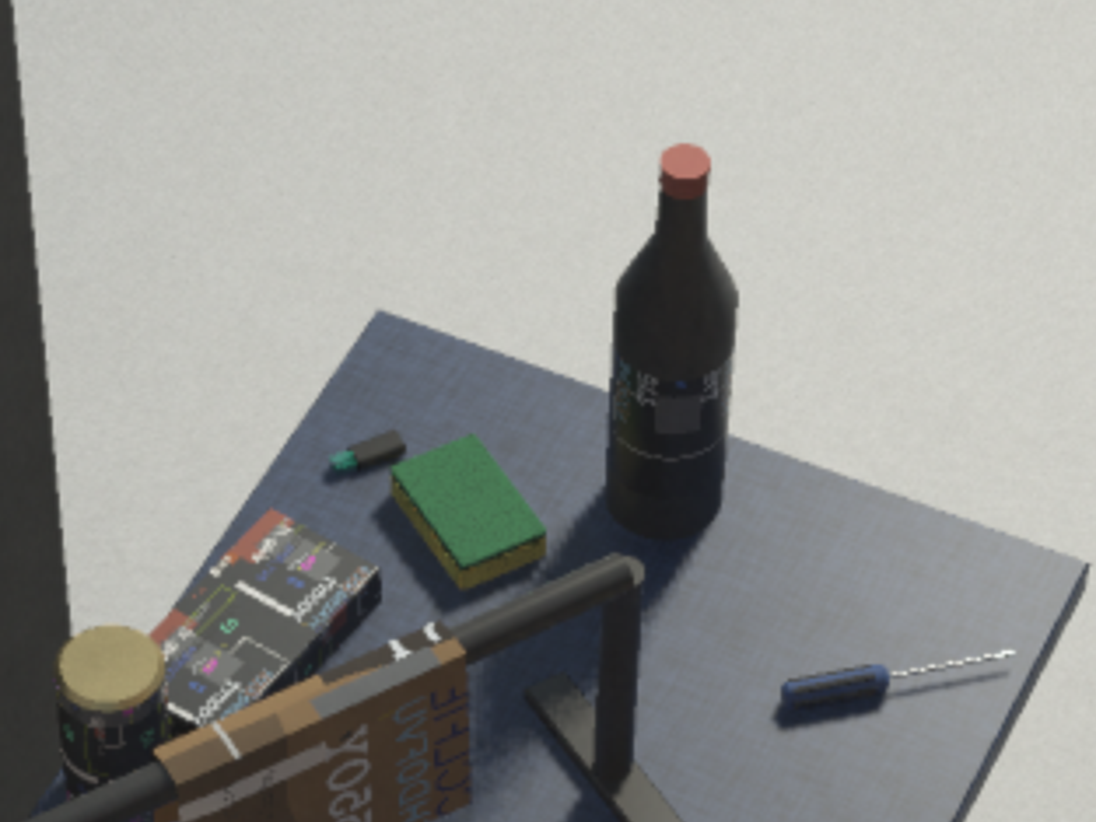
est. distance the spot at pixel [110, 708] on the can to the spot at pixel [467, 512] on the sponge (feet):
1.1
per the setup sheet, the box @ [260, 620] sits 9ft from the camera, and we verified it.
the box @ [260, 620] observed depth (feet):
9
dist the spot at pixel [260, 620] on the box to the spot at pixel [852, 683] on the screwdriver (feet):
1.2
